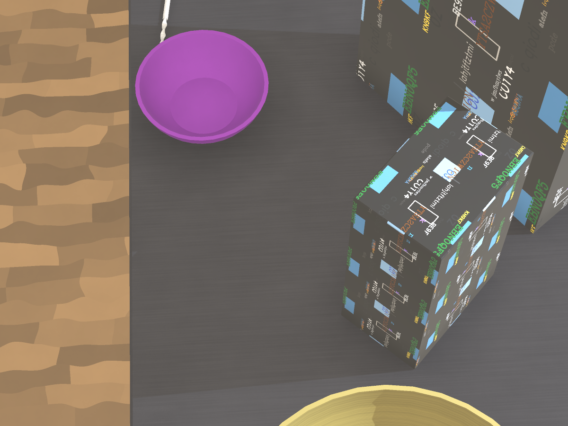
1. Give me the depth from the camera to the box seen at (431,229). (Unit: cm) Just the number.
73.4
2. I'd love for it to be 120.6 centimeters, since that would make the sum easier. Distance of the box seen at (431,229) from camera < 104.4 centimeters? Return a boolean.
True
